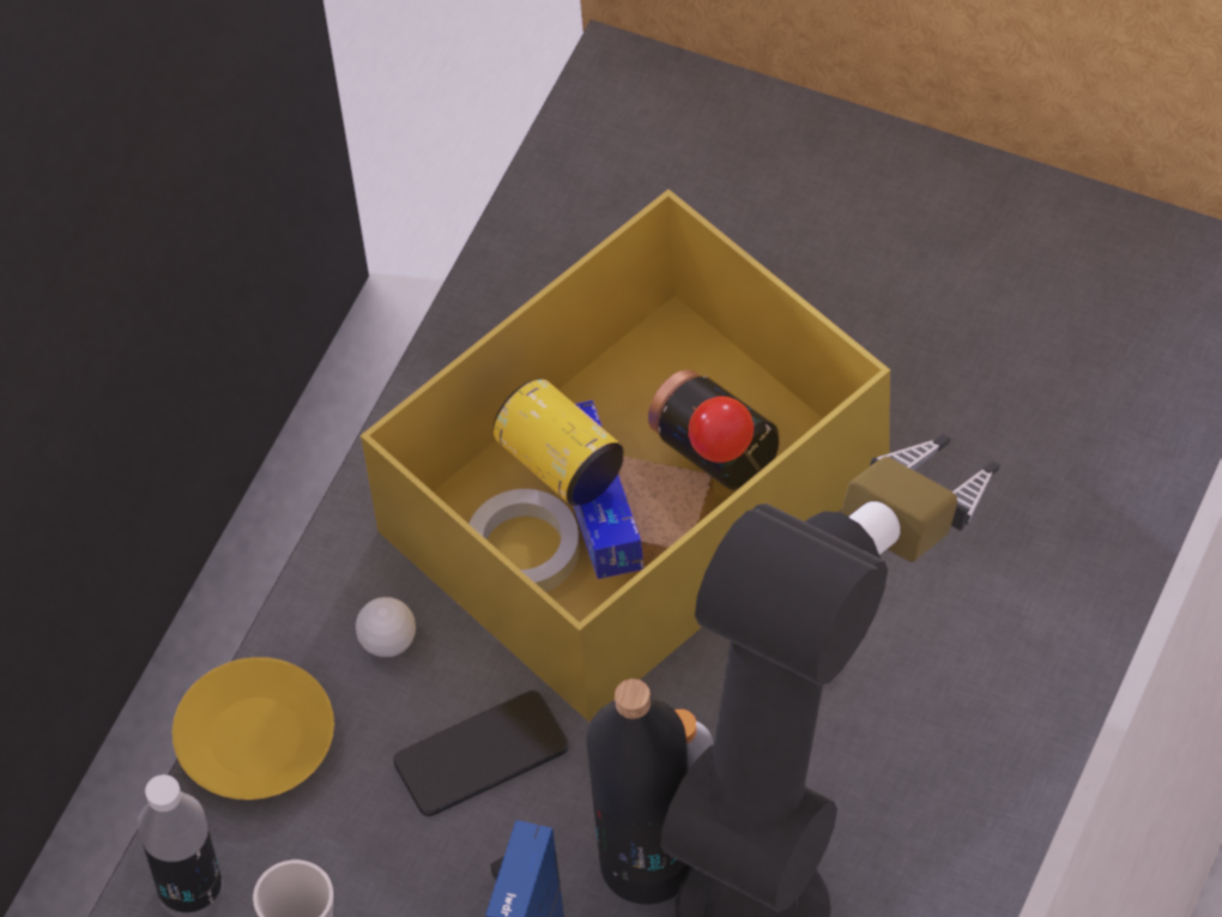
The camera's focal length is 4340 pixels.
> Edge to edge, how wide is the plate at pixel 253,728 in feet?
0.5
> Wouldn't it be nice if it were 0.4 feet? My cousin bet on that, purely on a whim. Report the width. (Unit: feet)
0.5
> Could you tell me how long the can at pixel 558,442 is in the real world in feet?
0.4
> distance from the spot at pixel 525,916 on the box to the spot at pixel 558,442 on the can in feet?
1.7
